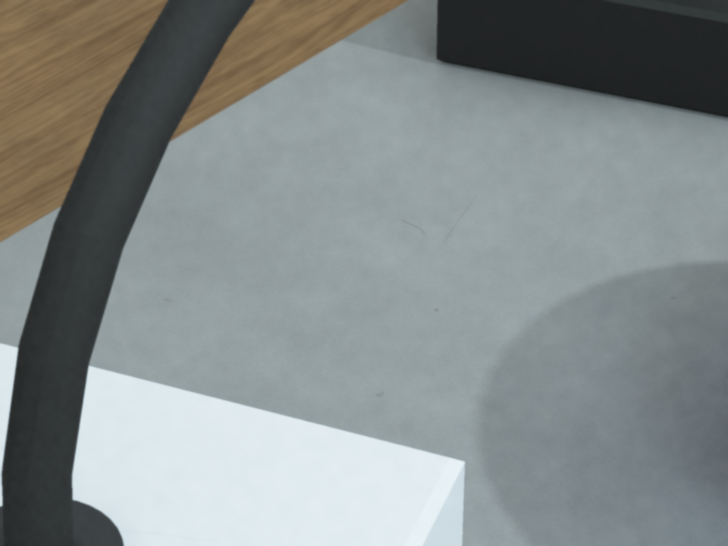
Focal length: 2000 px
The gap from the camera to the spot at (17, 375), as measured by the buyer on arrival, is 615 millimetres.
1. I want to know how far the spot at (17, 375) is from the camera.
615 millimetres
